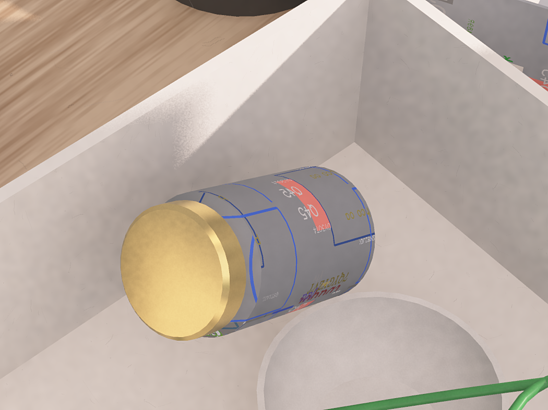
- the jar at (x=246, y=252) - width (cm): 6
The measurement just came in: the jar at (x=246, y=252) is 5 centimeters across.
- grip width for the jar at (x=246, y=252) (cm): 5
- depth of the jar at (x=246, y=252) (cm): 52
